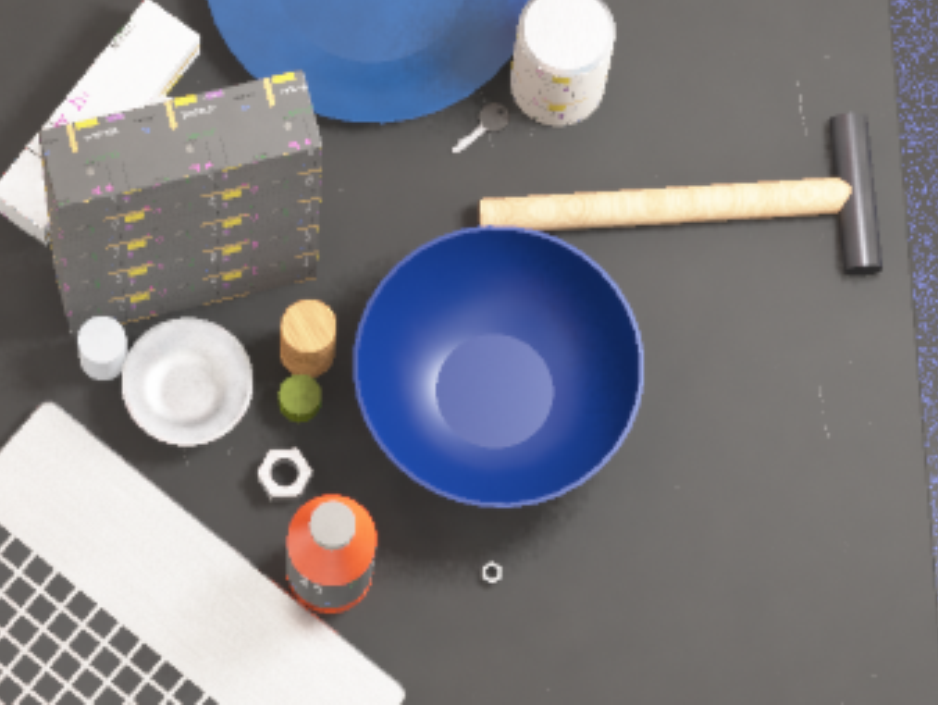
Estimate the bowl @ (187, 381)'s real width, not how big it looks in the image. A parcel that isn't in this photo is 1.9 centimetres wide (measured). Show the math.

Depth ≈ 386.8 cm
Endpoints: (123, 381), (251, 381)
Apparent size = 251 - 123 = 128 px
Focal length ≈ 5660 px
Actual size = depth * apparent size / focal length = 386.8 * 128 / 5660 = 8.7 cm
